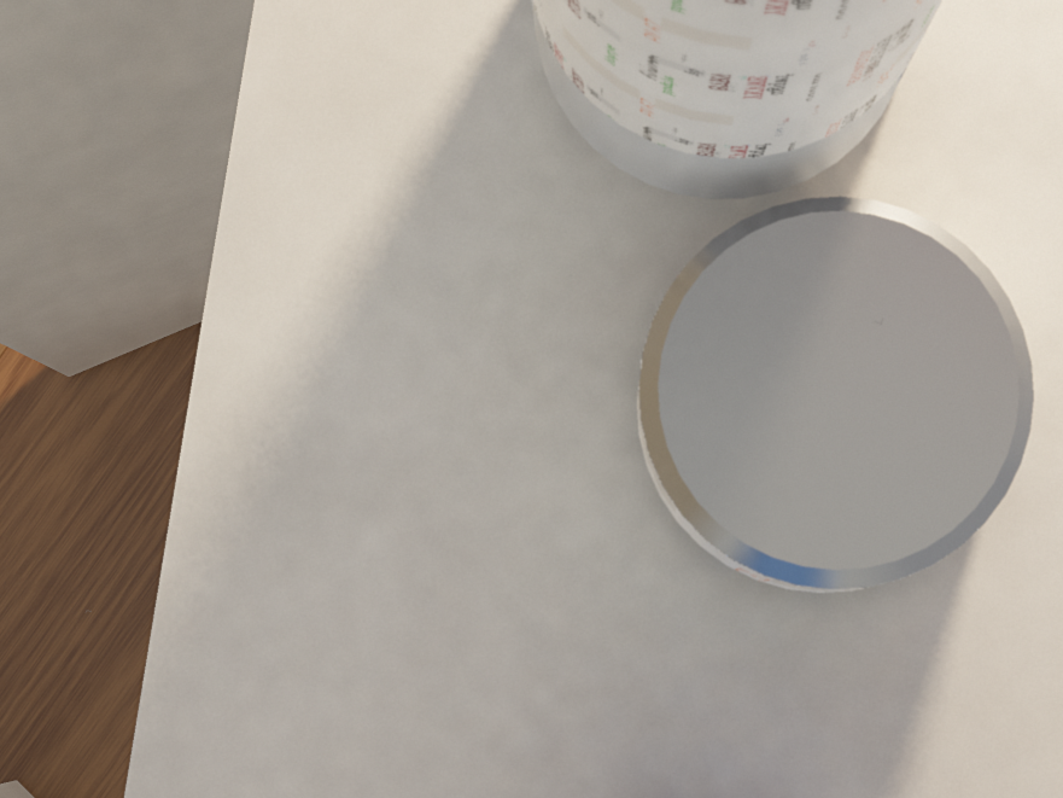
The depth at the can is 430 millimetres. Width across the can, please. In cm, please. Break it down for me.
Distance = 43.0 cm (from the question)
Endpoints: (637, 394), (1033, 394)
Size in pixels = 1033 - 637 = 396 px
Focal length: about 2010 px
True size = distance * size in pixels / focal length = 43.0 * 396 / 2010 = 8.5 cm
